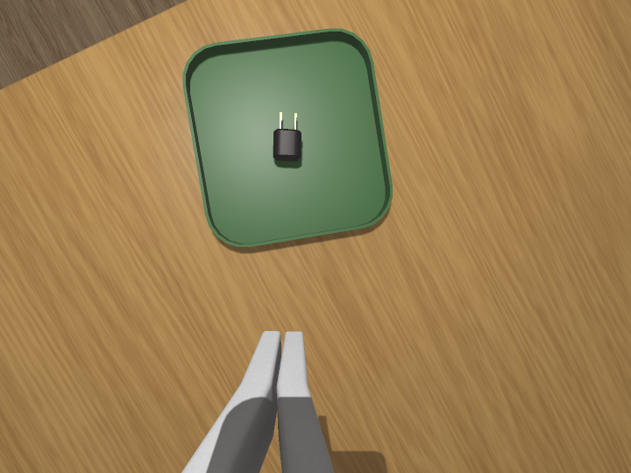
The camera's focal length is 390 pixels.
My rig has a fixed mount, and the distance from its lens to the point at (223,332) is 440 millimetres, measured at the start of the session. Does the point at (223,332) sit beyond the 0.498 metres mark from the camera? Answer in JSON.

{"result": false}

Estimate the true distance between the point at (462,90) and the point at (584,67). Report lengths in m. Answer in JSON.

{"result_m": 0.157}

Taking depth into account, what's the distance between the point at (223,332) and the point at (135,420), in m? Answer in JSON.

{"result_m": 0.139}

